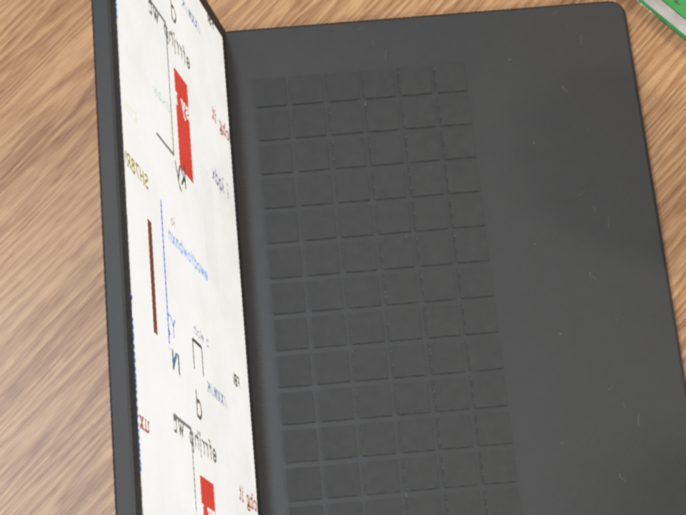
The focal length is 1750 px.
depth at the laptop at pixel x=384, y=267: 89 cm
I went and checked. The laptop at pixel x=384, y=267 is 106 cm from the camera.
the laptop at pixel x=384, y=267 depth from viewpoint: 106 cm
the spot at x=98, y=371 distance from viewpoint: 105 cm
